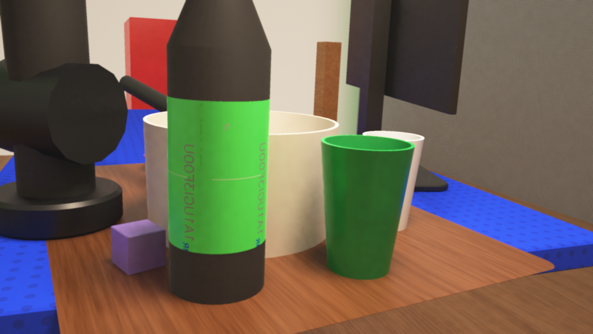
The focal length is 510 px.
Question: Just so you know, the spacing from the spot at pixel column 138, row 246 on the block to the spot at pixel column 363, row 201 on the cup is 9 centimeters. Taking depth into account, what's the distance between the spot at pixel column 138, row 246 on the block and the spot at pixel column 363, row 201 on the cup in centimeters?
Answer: 9

